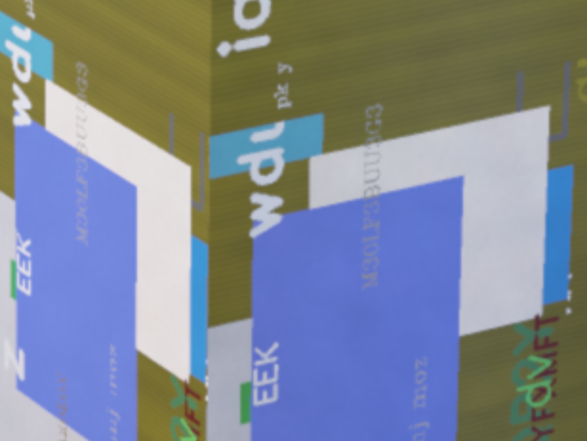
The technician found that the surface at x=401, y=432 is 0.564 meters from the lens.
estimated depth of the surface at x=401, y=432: 0.564 meters
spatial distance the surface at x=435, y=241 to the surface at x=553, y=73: 0.024 meters
